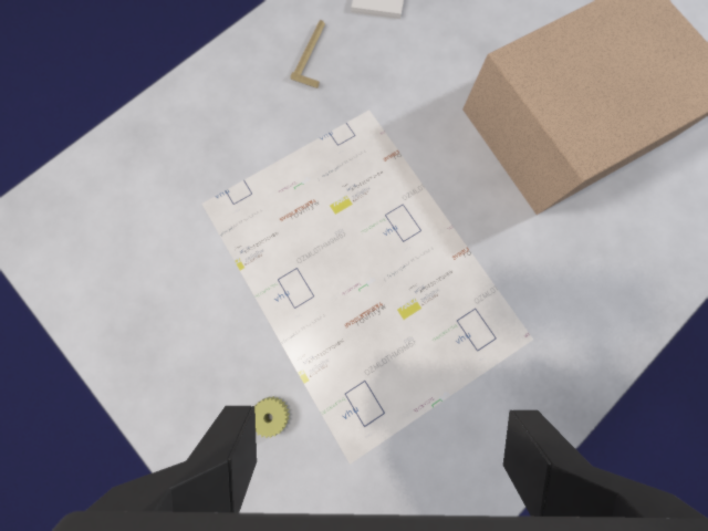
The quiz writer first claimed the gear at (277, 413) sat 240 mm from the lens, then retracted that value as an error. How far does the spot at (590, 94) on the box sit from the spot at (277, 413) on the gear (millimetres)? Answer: 395 mm
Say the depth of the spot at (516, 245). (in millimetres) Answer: 374 mm
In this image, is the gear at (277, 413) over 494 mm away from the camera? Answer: no
